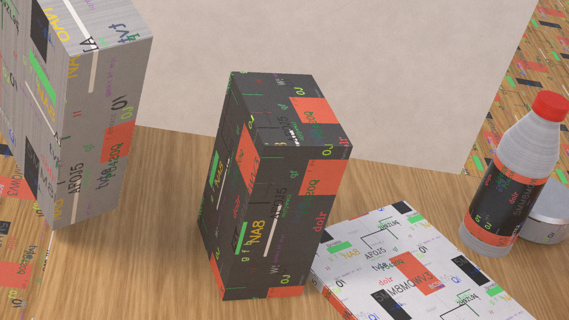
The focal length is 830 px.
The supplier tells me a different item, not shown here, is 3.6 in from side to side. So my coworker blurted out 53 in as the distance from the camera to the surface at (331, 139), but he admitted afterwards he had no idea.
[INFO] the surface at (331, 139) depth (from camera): 23.5 in
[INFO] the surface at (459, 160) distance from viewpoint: 52.8 in
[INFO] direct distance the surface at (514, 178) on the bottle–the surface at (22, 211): 51.2 in
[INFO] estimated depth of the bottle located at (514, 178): 28.9 in
